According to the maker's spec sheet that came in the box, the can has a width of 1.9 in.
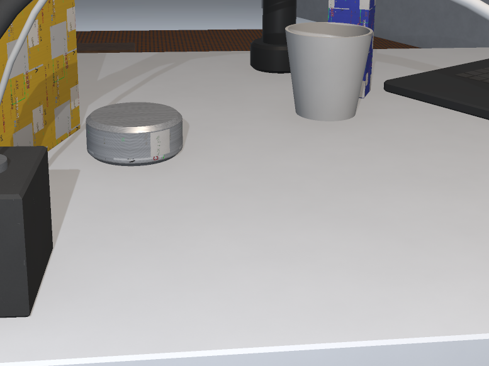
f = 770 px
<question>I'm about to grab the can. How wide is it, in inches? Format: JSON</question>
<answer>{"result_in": 1.9}</answer>
